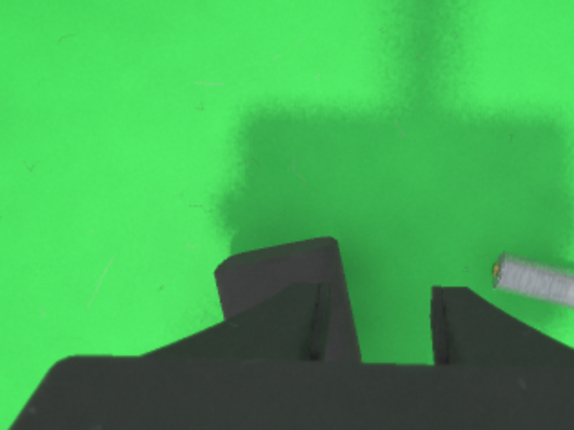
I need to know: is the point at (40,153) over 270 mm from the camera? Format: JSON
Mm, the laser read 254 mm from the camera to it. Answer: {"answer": false}
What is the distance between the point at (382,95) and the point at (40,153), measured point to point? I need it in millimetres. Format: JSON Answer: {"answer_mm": 113}
